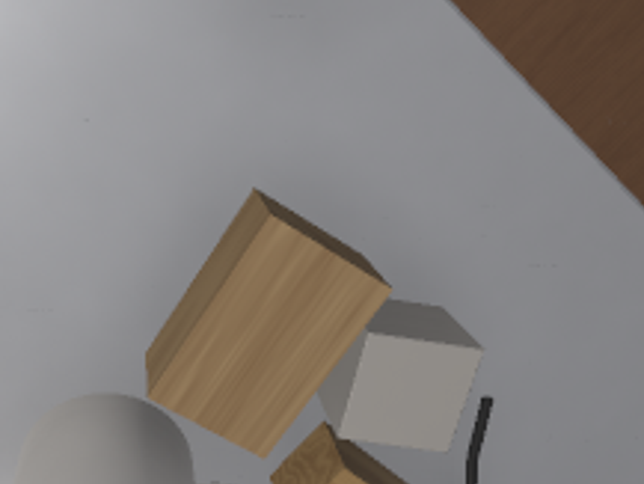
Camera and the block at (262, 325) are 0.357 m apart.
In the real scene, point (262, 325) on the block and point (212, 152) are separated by 0.084 m, point to point.
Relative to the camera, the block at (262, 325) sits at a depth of 0.357 m.
